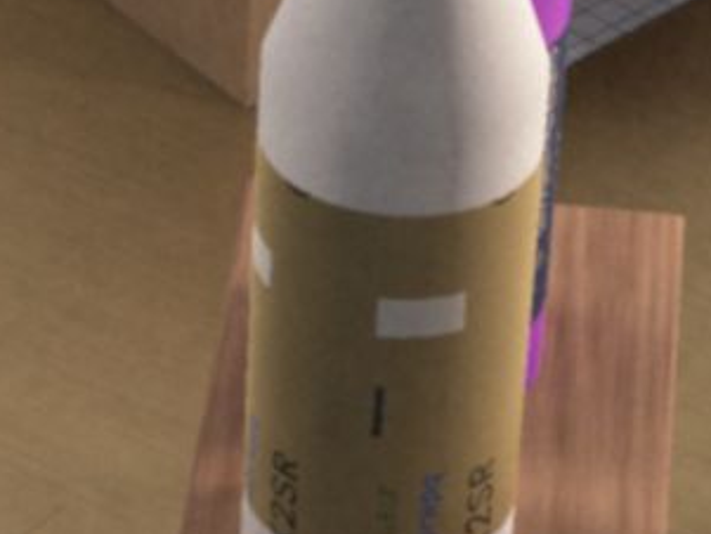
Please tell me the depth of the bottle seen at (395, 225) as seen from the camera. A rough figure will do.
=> ~75cm
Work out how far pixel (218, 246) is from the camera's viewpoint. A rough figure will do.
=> ~101cm
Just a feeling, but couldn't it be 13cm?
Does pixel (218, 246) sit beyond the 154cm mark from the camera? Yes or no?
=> no
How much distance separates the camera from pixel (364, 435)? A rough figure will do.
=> ~78cm
